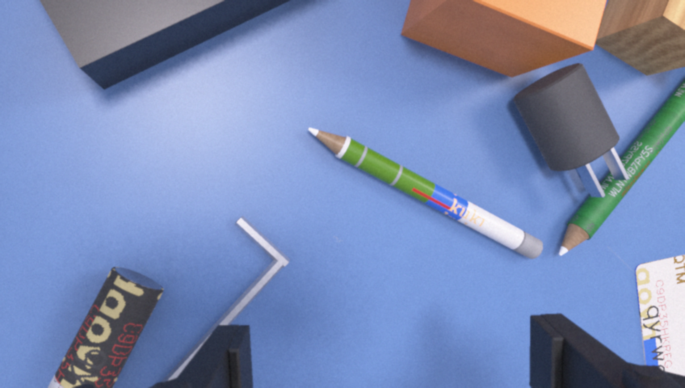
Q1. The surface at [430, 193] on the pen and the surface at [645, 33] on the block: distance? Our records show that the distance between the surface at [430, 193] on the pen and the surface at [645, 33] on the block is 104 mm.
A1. Straight line: 104 mm.

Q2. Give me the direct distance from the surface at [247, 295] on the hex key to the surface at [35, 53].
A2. I get 109 mm.

